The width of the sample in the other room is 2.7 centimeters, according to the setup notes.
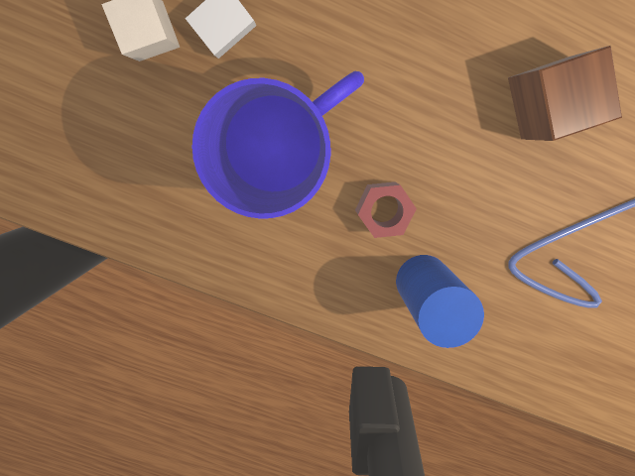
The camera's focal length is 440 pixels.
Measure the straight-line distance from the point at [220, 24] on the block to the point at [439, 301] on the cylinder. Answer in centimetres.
approx. 23.9 centimeters

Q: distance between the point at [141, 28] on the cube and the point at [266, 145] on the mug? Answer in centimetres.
approx. 11.1 centimeters

